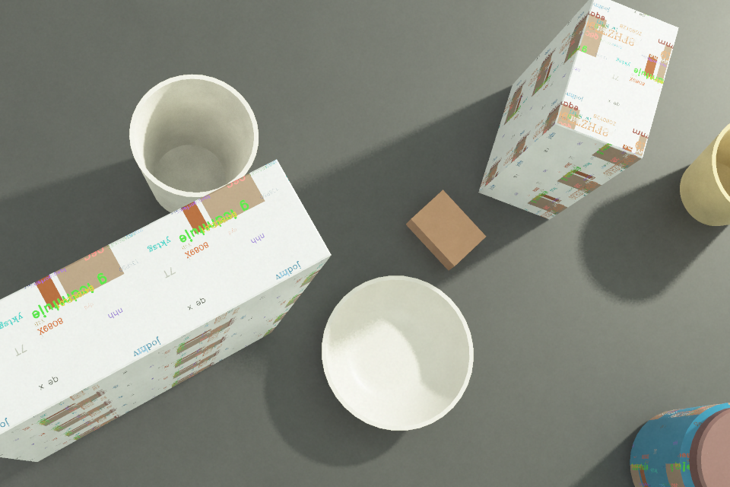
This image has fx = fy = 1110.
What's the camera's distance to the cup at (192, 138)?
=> 80.6 centimeters.
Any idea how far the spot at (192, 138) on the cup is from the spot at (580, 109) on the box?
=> 28.4 centimeters.
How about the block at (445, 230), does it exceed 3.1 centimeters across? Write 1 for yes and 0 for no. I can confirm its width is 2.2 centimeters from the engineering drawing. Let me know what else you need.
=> 0.
